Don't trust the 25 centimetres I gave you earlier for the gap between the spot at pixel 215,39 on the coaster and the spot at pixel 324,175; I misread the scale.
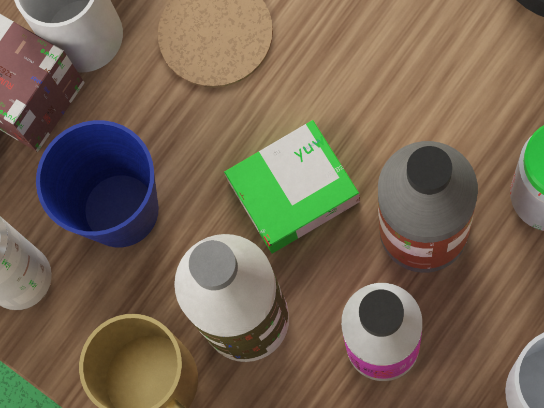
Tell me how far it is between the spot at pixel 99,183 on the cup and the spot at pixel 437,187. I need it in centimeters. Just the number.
31.8

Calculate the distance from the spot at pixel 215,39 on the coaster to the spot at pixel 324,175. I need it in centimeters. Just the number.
15.5

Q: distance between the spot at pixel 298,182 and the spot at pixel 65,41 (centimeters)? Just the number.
21.2

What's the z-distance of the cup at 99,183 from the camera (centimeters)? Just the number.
108.4

